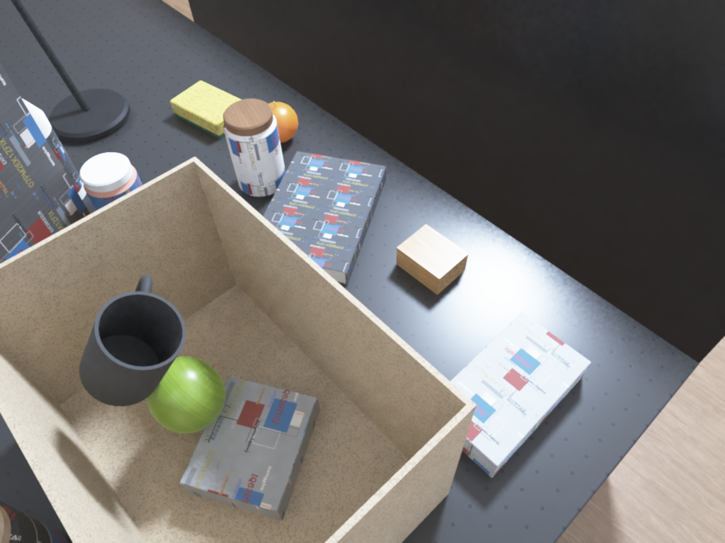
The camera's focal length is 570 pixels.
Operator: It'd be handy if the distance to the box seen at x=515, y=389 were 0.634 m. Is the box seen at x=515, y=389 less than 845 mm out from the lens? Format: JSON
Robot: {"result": true}
